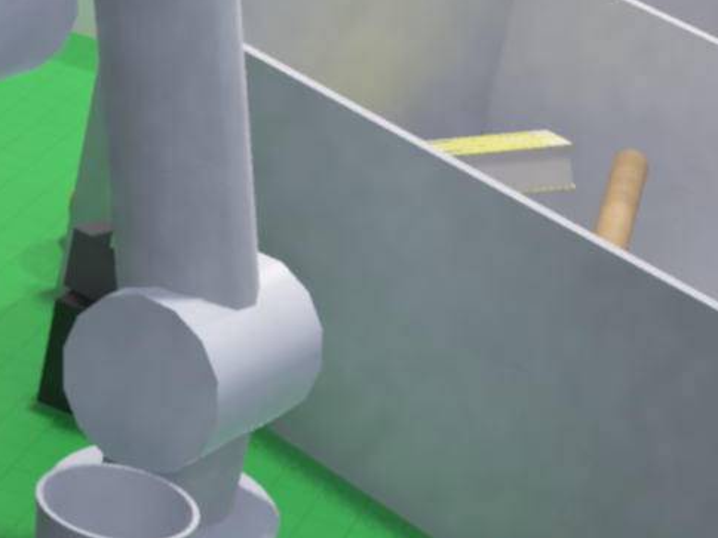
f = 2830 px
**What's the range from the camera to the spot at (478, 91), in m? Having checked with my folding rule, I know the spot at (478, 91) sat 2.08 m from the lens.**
2.08 m

